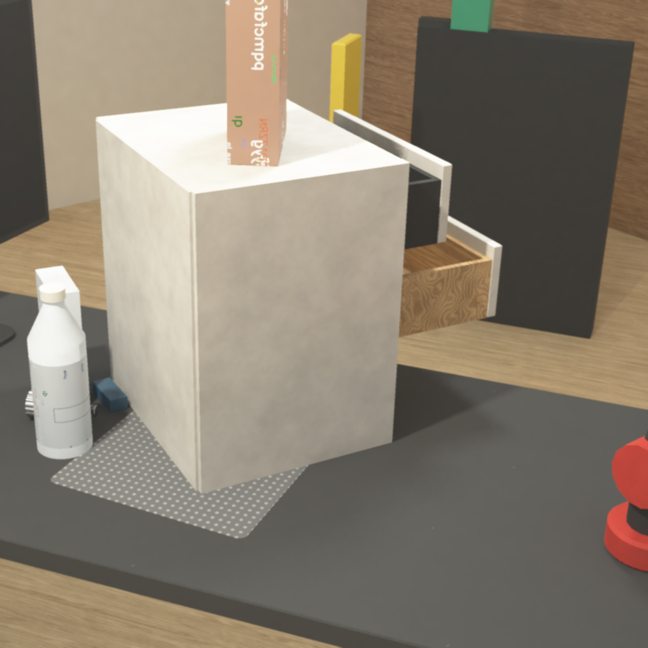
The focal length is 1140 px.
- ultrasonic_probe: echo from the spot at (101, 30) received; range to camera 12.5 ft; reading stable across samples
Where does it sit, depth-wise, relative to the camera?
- 12.5 ft
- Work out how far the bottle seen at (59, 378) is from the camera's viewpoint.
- 3.9 ft
